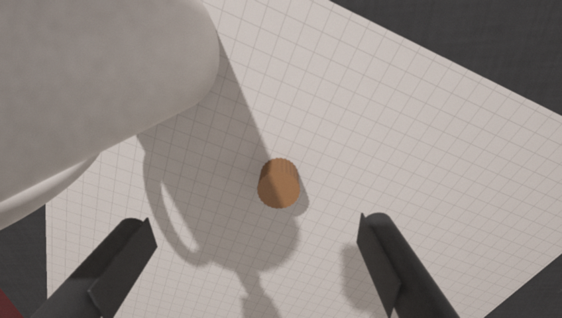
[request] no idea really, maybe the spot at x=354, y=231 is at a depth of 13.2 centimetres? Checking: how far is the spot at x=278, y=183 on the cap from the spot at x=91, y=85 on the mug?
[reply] Estimated: 9.5 centimetres.
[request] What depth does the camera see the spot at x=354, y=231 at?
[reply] The depth is 16.3 centimetres.
